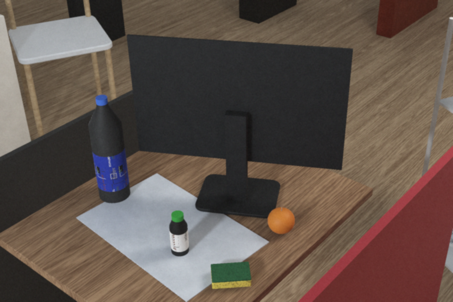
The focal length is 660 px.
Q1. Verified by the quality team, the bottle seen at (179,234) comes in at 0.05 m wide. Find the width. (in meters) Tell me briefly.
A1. 0.05 m wide.

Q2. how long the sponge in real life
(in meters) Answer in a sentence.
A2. It's 0.11 m long.

